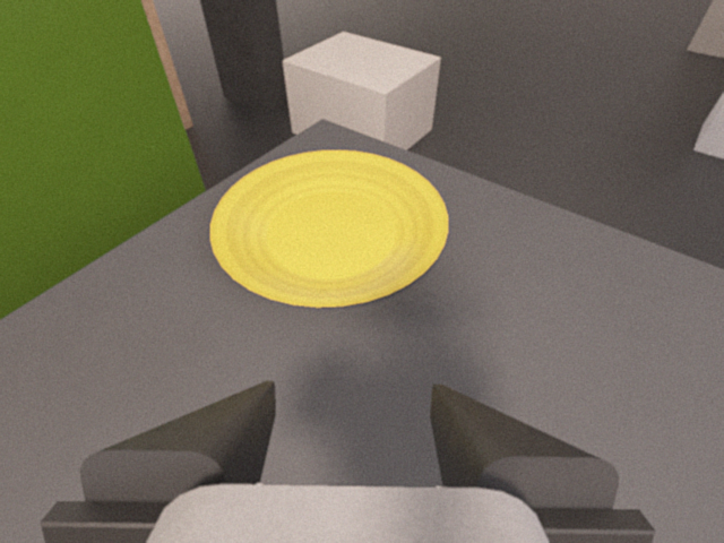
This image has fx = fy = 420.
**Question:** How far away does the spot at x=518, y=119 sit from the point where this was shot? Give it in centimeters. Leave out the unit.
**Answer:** 196

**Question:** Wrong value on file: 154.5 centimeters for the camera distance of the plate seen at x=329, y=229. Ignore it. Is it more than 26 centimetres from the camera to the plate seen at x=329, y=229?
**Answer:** yes

